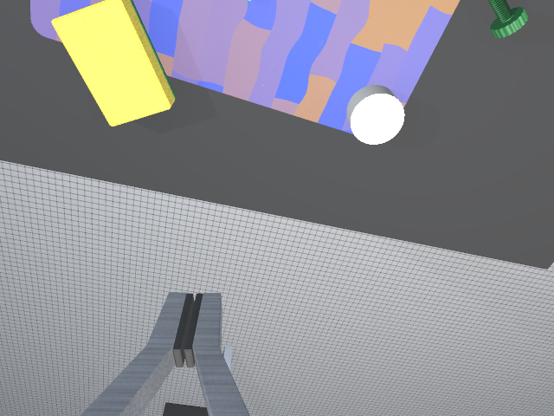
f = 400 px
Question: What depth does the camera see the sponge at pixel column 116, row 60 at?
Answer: roughly 36.7 centimeters

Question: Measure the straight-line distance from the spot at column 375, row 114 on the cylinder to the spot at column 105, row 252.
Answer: roughly 148.8 centimeters

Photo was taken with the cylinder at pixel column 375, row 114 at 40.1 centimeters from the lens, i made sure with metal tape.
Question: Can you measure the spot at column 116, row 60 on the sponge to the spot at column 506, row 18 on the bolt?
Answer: roughly 35.2 centimeters

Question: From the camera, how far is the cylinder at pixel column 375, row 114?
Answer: 40.1 centimeters

